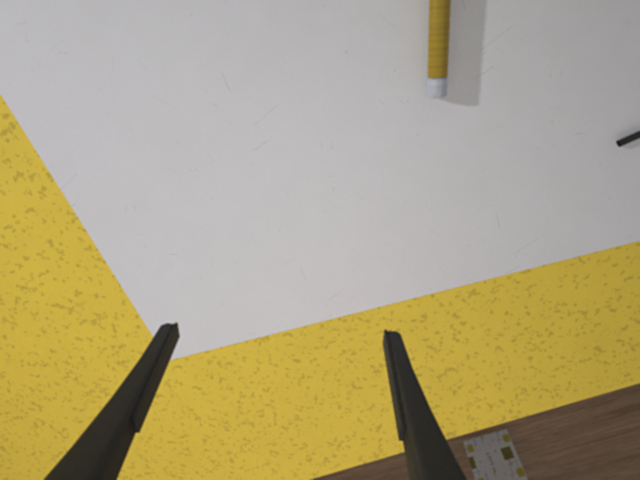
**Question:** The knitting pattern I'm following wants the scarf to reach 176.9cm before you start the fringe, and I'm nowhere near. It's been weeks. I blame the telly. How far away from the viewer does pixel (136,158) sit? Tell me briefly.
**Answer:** Roughly 33.4cm from the viewpoint.

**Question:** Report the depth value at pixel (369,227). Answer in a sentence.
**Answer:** It's roughly 35.8cm from the lens.

